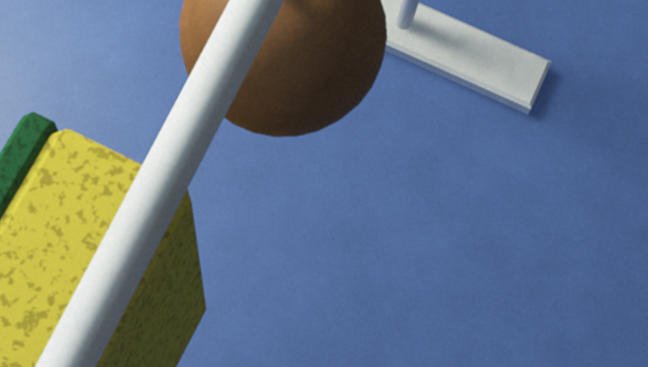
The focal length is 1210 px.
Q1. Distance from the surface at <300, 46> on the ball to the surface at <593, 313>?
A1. approx. 42.4 centimetres

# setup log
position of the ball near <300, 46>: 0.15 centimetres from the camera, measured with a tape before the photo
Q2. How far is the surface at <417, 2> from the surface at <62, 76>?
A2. approx. 19 centimetres

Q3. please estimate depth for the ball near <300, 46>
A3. About 23 centimetres, going by the photo. Is 0.15 centimetres a typo?

